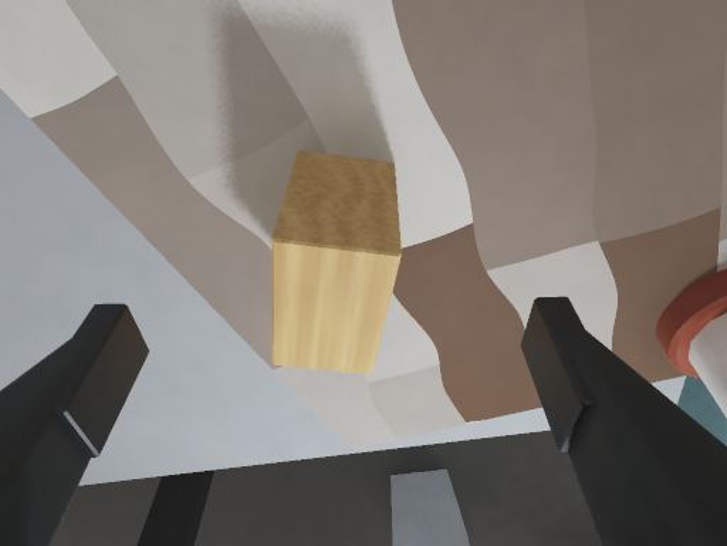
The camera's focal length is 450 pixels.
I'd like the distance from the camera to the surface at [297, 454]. Approximately 415mm
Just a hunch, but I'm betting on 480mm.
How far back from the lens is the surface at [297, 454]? Approximately 415mm
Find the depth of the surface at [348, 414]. Approximately 368mm
